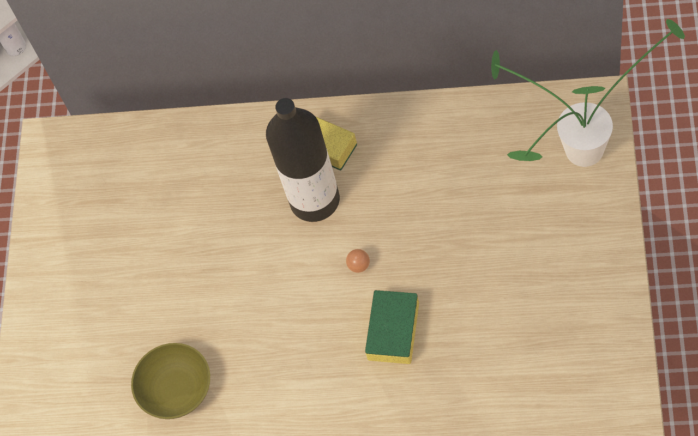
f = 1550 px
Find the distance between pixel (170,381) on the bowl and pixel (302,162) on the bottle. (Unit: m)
0.43 metres.
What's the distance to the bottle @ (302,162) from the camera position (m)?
2.46 metres.
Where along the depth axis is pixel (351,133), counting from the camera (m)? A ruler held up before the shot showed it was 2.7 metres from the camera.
2.7 metres.
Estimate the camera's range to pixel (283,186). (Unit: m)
2.61 metres.
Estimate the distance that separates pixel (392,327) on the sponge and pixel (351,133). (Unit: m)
0.37 metres.
